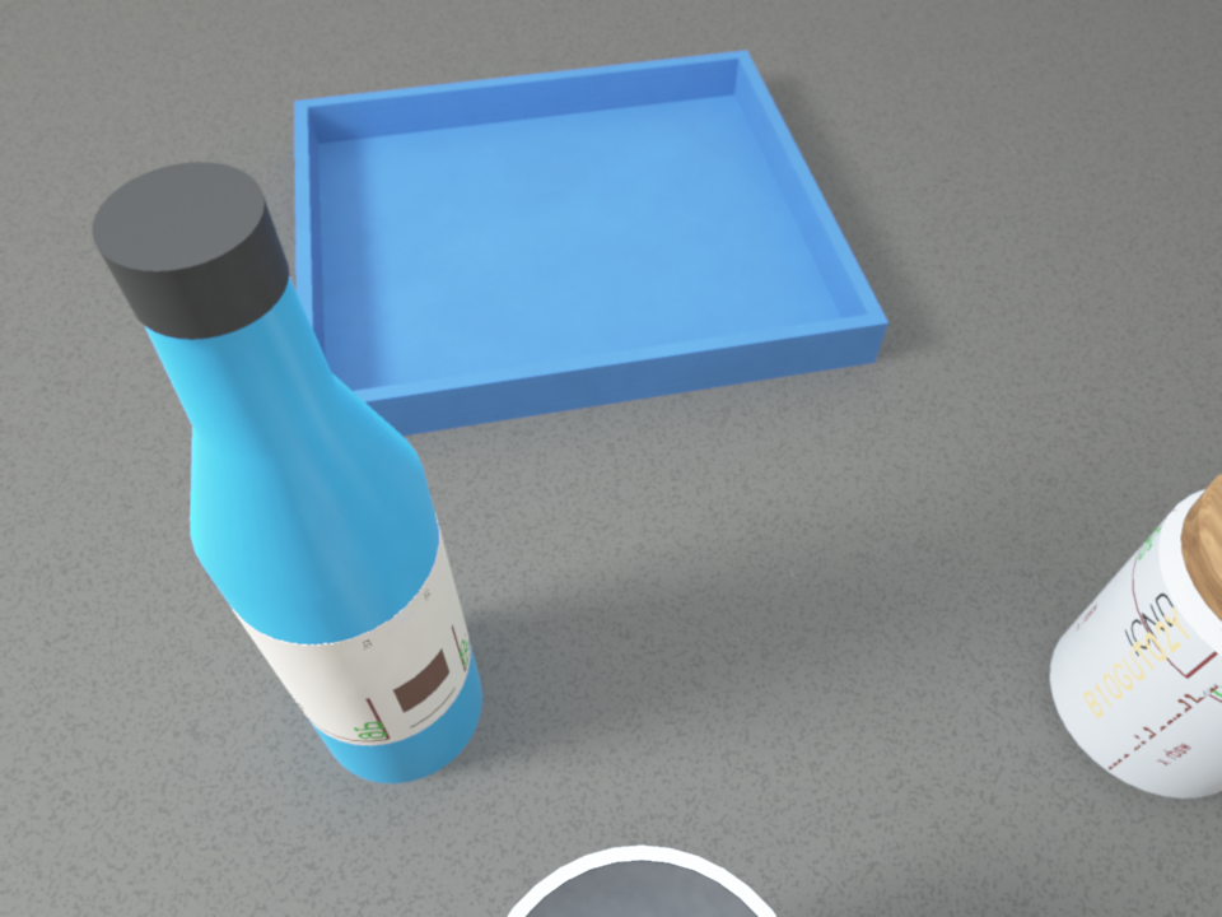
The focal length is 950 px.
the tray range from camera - 20 inches
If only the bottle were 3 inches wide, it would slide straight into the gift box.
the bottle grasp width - 2 inches
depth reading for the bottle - 8 inches
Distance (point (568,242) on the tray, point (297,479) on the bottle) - 13 inches
